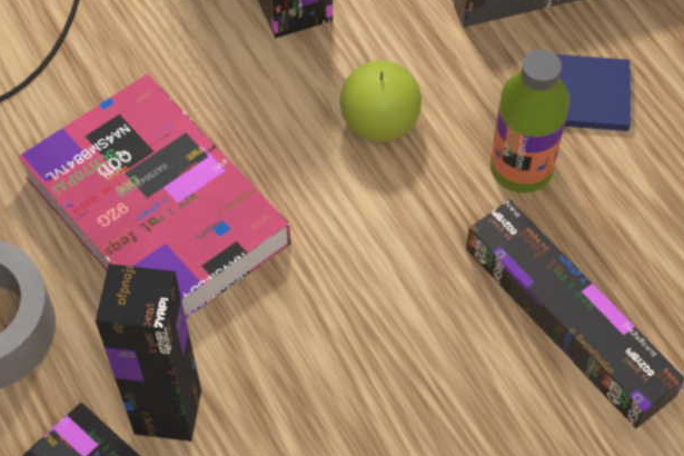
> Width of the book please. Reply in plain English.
I'd say 137 mm.
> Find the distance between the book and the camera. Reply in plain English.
Looks like 1188 mm.
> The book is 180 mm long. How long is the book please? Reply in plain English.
180 mm.
